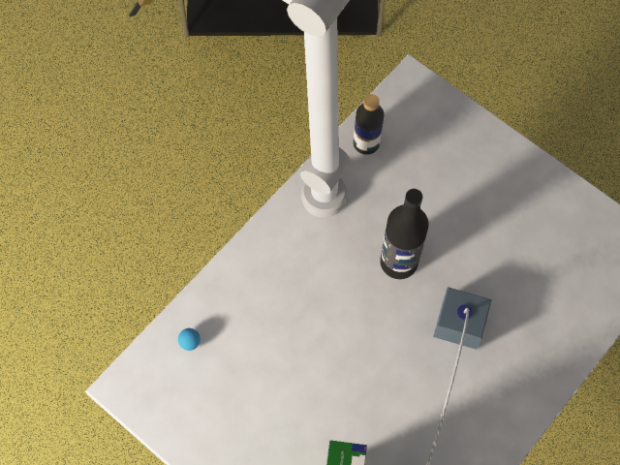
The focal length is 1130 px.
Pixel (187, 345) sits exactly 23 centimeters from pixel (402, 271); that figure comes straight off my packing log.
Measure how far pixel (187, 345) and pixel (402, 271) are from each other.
23 centimeters

